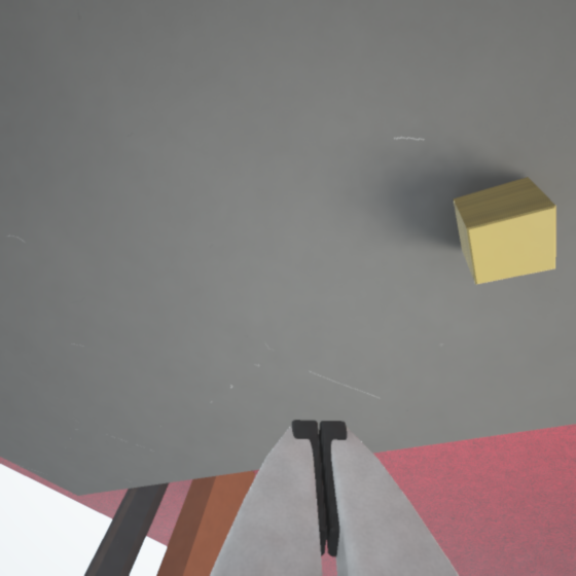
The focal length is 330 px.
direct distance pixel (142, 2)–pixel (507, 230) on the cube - 19.3 cm.
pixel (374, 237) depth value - 20.1 cm.
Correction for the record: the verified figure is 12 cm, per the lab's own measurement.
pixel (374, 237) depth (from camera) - 12 cm.
